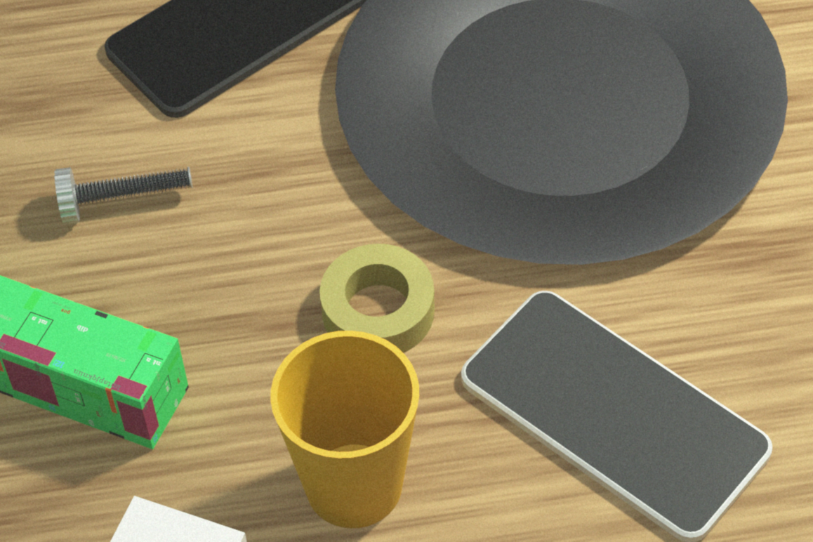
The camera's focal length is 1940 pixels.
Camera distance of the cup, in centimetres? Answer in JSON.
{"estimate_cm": 91.5}

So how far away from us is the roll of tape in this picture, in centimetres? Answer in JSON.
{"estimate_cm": 98.1}

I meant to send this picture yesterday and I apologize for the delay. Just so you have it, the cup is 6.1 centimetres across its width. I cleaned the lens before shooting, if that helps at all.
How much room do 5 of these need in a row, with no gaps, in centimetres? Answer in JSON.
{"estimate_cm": 30.5}

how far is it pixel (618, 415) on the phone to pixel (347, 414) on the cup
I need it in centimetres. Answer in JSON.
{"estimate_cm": 13.1}

